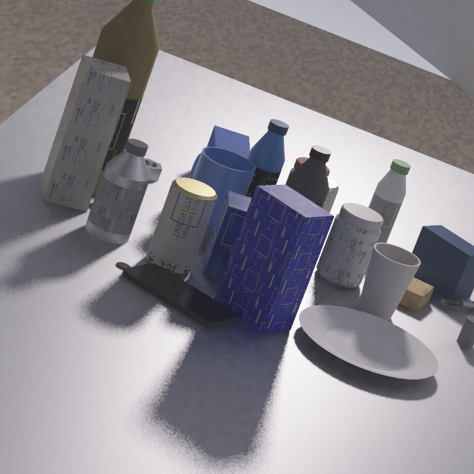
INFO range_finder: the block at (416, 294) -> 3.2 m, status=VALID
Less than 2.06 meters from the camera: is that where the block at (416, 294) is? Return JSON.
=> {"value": false}
